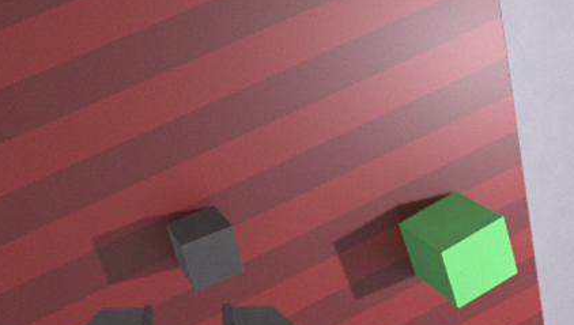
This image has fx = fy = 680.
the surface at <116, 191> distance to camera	38.6cm
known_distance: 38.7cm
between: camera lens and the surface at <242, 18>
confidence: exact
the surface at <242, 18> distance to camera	38.7cm
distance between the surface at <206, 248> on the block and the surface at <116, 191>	6.2cm
